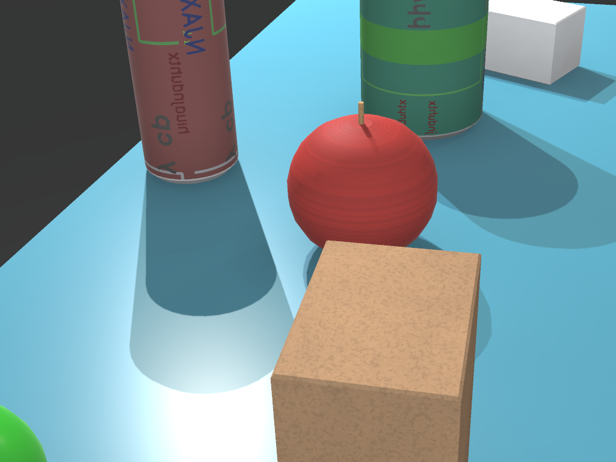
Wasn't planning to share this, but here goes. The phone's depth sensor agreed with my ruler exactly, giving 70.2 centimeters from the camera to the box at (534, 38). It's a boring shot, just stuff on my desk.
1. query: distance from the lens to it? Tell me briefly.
70.2 centimeters, going by the figure you gave.
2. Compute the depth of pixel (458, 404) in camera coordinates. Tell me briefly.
25.4 centimeters from the camera.
